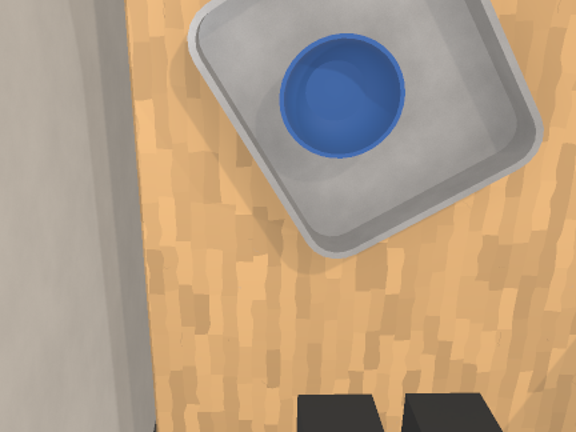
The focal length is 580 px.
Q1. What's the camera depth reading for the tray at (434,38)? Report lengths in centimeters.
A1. 40

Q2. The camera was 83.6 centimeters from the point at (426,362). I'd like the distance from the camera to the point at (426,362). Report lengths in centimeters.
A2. 83.6

